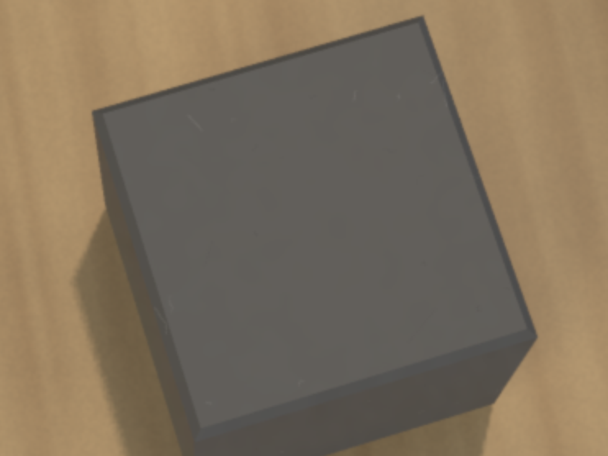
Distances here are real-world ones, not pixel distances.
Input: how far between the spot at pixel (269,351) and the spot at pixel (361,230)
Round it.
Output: 2 cm
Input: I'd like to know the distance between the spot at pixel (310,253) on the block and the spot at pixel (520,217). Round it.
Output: 6 cm
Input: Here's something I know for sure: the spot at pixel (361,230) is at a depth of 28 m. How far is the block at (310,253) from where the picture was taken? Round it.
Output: 28 cm
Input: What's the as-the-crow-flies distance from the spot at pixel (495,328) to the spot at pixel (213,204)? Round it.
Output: 4 cm
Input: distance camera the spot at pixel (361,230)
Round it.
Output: 28 m can't be right. It looks like about 28 cm.
